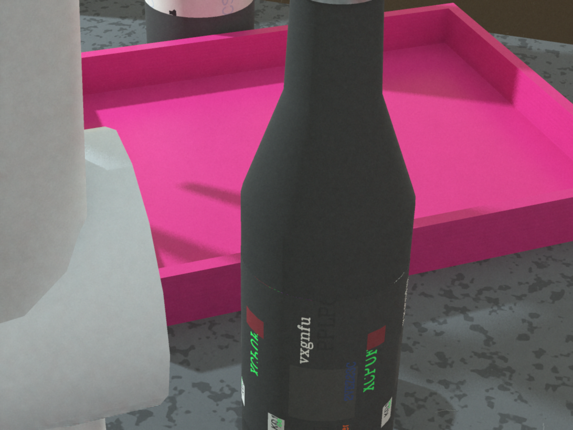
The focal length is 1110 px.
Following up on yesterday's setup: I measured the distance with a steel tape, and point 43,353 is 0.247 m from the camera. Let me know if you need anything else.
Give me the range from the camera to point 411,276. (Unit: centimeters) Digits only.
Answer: 57
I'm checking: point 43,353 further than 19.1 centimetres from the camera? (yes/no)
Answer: yes
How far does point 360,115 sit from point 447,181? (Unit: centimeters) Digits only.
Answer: 30.2
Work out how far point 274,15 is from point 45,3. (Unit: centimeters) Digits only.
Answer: 65.8
